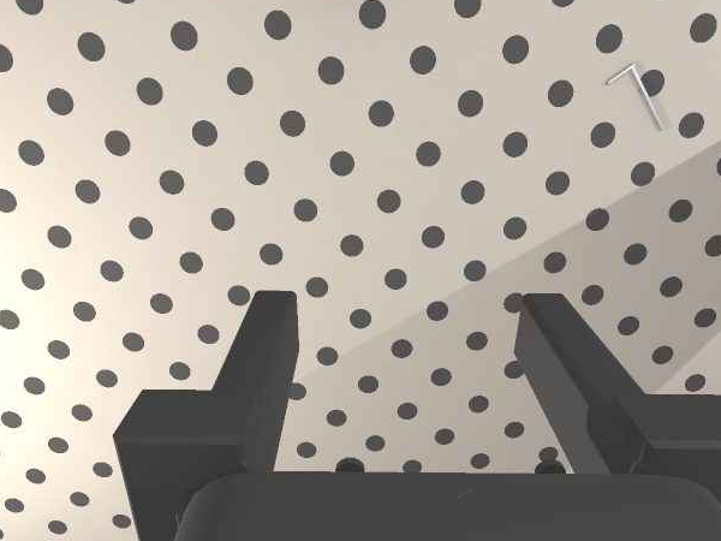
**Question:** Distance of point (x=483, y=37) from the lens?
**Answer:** 339 mm from the camera.

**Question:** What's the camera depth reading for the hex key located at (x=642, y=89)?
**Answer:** The camera is 349 mm from the hex key located at (x=642, y=89).

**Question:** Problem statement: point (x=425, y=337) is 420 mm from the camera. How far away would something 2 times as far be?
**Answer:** That would be 840 mm.

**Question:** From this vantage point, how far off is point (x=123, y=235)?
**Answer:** That's 385 mm.

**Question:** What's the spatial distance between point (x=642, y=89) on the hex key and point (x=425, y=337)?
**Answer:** Straight line: 246 mm.

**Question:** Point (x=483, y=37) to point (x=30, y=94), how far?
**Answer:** I get 320 mm.

